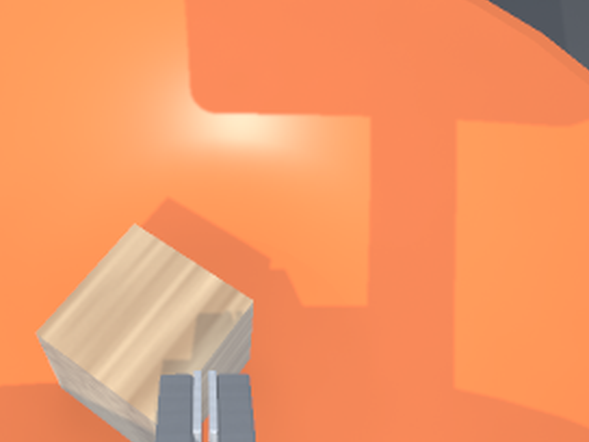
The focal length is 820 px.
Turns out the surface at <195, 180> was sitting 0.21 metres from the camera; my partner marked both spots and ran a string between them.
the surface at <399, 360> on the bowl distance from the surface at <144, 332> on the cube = 0.06 metres
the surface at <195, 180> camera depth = 0.21 metres
